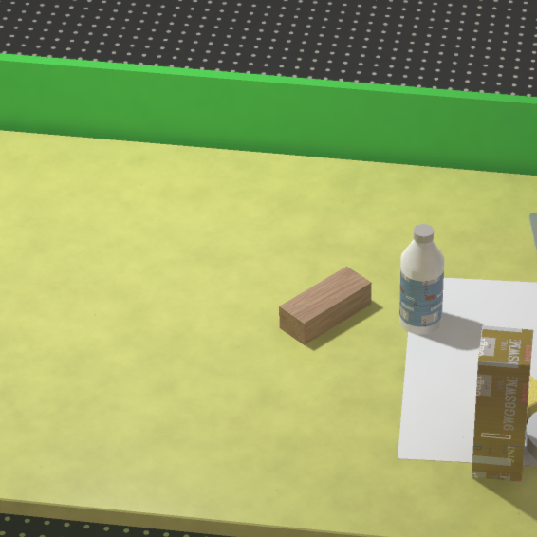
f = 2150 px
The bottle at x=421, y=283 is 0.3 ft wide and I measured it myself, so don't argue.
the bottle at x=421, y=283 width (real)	0.3 ft
